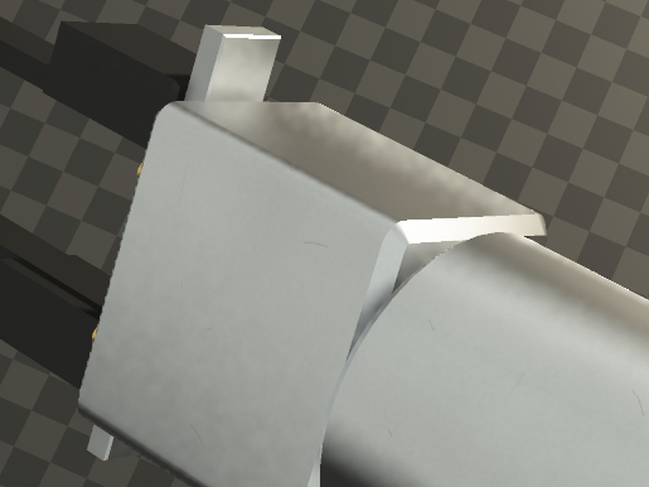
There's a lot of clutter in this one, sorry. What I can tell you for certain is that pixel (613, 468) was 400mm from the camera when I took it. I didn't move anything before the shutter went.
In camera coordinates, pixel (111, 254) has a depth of 784mm.
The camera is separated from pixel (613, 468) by 400mm.
